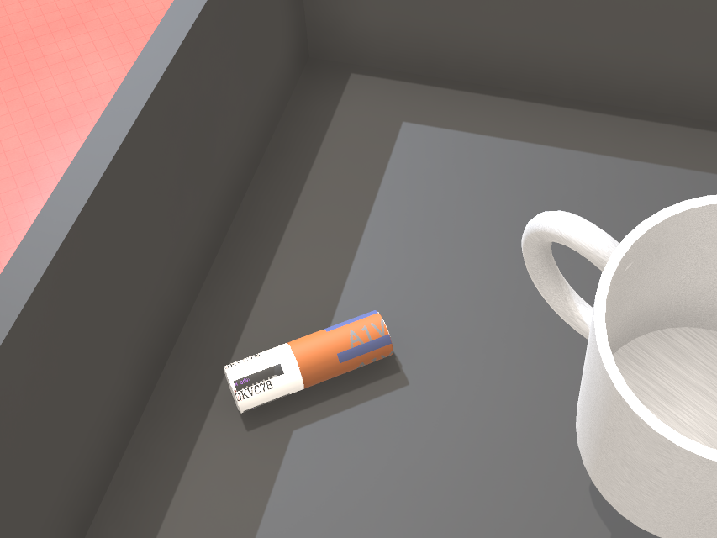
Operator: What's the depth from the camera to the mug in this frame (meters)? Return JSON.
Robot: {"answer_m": 0.346}
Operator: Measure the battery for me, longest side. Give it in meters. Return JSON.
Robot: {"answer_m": 0.07}
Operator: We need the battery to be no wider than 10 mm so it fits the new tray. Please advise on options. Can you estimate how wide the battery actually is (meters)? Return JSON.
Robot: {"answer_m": 0.02}
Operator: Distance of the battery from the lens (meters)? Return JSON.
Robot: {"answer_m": 0.402}
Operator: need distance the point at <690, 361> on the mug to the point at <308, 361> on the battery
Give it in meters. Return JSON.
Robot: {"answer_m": 0.154}
